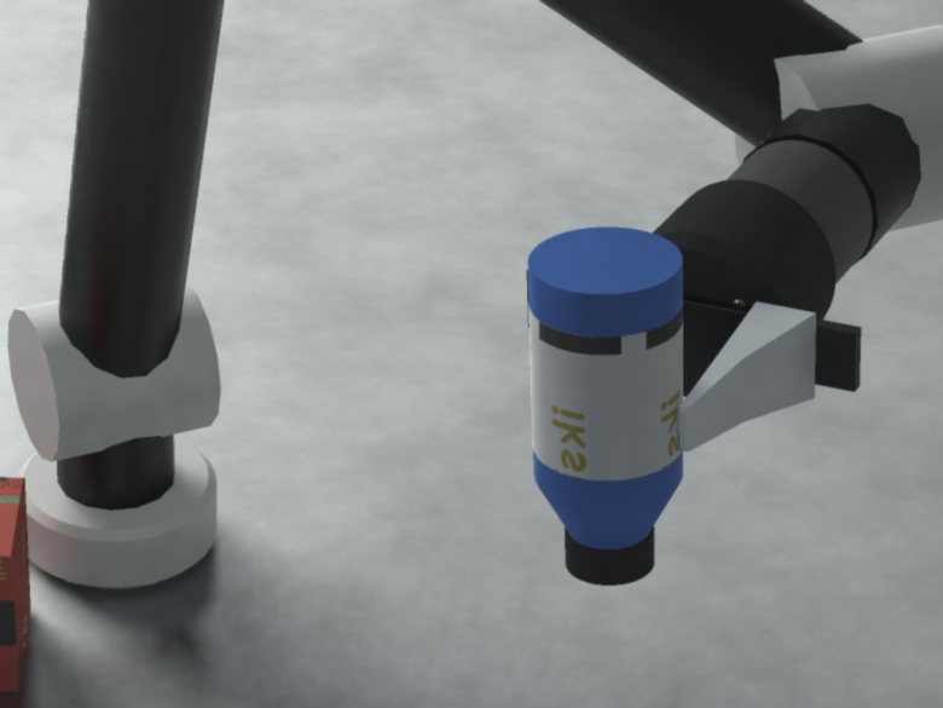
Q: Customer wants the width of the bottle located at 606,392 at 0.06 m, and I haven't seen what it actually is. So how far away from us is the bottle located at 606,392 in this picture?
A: ~1.04 m
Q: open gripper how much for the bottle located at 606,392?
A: ~0.05 m
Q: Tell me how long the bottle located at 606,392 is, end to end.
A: ~0.12 m
